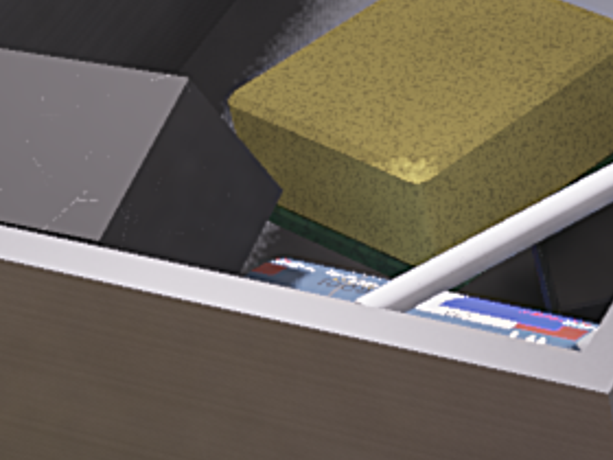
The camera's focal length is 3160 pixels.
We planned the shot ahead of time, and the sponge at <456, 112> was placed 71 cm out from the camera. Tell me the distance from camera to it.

71 cm

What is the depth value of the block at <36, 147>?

65.1 cm

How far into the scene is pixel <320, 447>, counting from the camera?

55.6 cm

